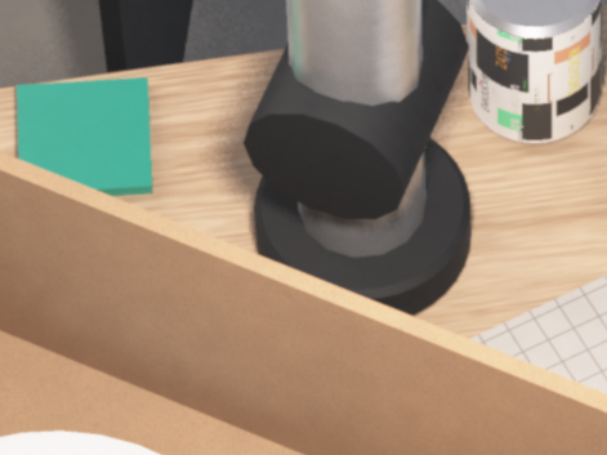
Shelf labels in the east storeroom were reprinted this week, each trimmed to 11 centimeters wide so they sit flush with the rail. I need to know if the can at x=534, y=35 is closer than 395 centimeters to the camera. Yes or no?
yes
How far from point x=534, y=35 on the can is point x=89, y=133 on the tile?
27 centimeters
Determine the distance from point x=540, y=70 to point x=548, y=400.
27 centimeters
